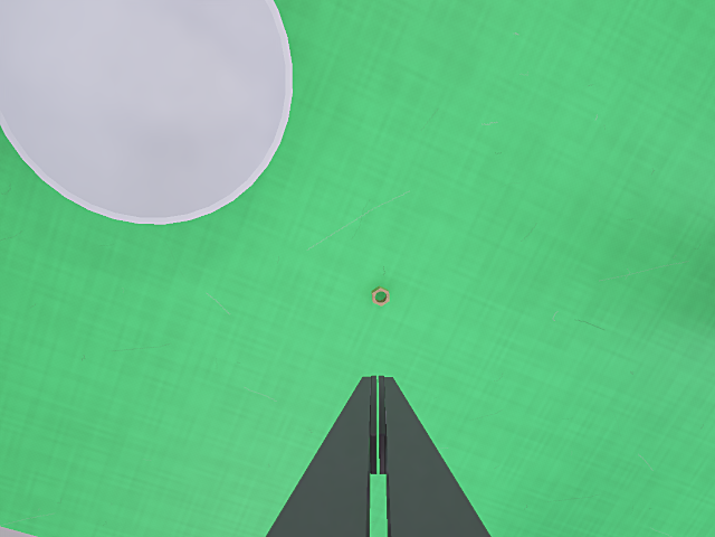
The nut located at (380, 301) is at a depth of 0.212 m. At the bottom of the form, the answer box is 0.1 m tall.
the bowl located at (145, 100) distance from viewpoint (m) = 0.185
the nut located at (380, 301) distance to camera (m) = 0.212
